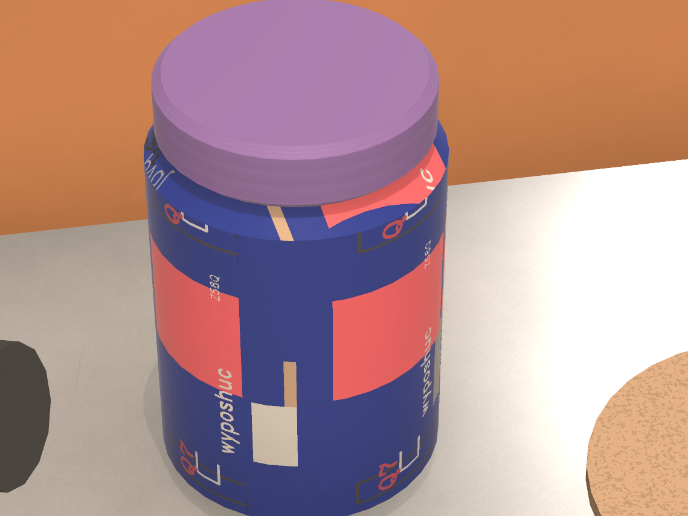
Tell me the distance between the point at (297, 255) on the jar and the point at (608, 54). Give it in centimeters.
16.9 cm
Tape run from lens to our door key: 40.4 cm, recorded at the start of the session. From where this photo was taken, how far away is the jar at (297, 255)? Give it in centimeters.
42.4 cm
